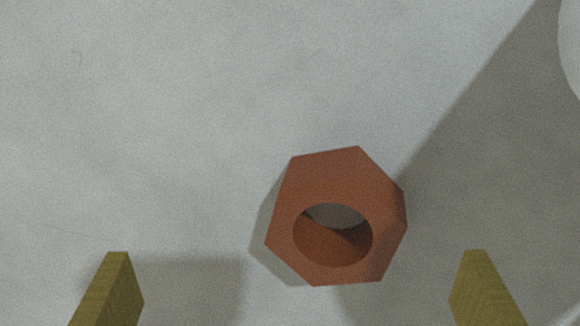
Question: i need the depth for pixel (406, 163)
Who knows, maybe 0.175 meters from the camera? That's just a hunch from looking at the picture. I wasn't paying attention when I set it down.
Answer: 0.131 meters.

